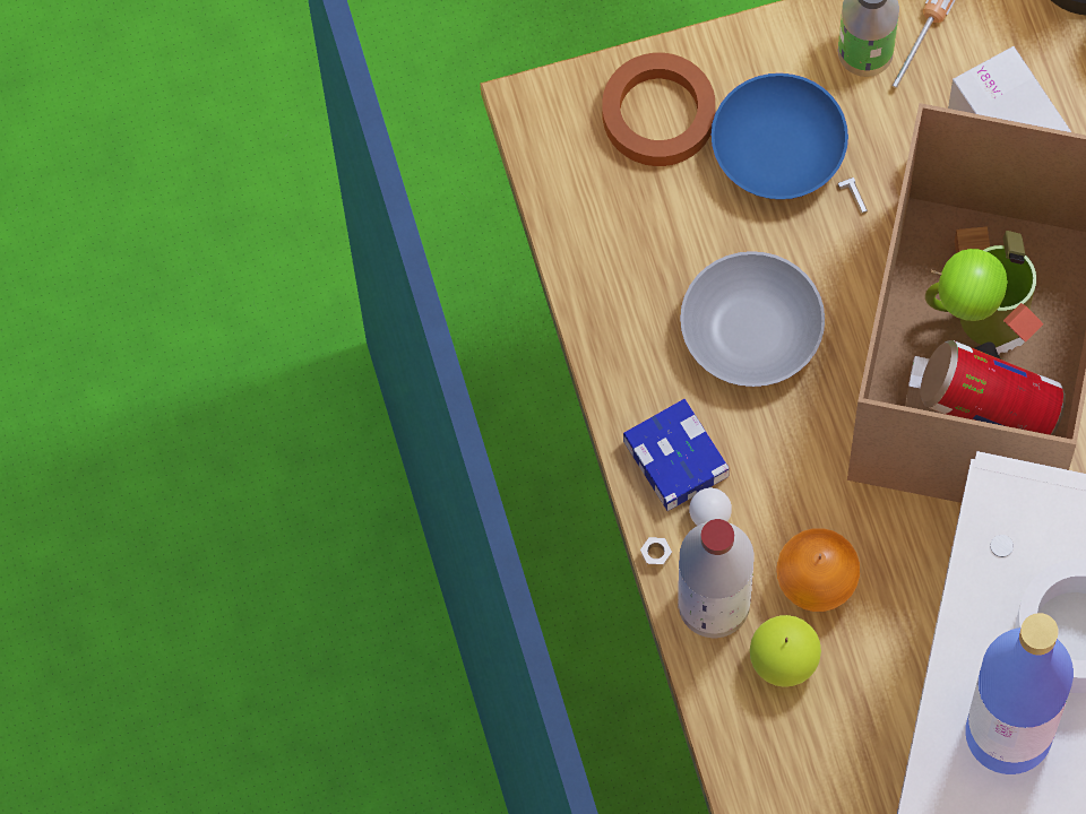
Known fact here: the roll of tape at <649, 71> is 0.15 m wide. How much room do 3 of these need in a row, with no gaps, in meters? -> Going by the figure you gave, it's 0.45 m.
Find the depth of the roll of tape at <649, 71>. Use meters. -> Depth: 5.75 m.
